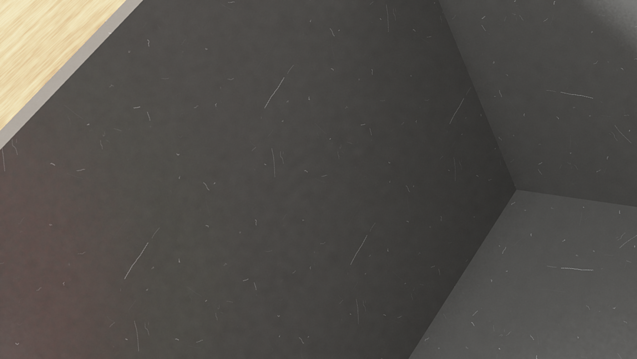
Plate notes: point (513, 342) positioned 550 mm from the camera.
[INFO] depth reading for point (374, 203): 534 mm
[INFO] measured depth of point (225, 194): 464 mm
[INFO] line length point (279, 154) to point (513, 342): 146 mm
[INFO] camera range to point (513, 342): 550 mm
